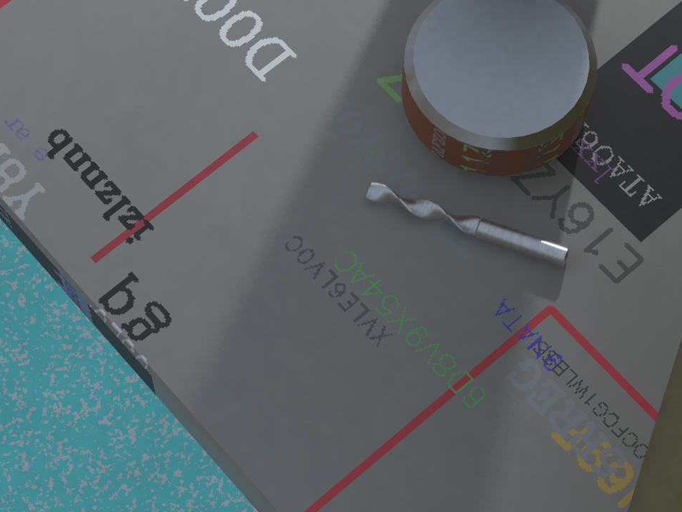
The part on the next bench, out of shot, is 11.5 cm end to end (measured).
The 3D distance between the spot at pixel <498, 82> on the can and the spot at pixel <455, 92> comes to 1.9 cm.
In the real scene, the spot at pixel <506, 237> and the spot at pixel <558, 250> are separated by 2.3 cm, point to point.
